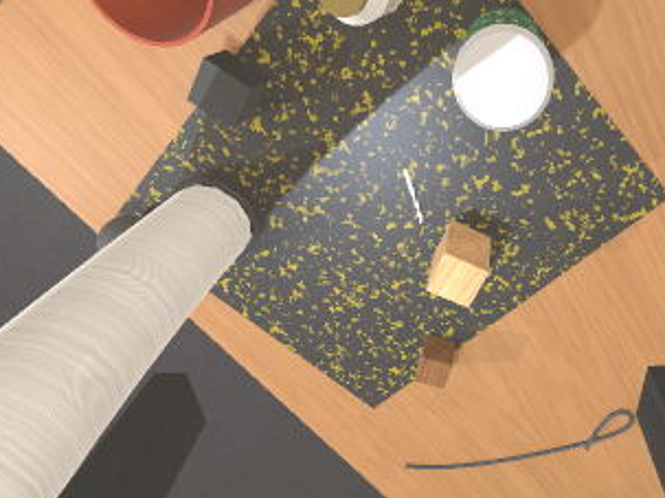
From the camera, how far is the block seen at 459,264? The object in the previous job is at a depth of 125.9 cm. Around 45.5 cm
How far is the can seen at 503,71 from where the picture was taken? Around 32.1 cm
